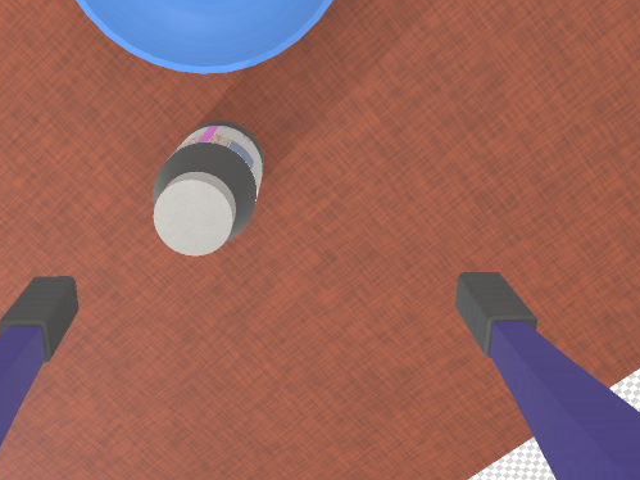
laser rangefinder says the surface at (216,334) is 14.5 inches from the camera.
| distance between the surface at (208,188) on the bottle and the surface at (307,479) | 9.2 inches |
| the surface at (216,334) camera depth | 14.5 inches |
